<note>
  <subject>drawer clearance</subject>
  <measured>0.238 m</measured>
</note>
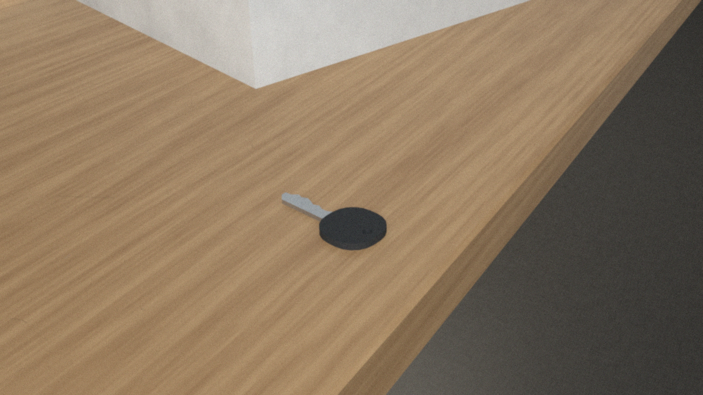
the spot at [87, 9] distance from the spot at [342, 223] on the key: 0.37 m
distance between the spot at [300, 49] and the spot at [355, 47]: 0.045 m
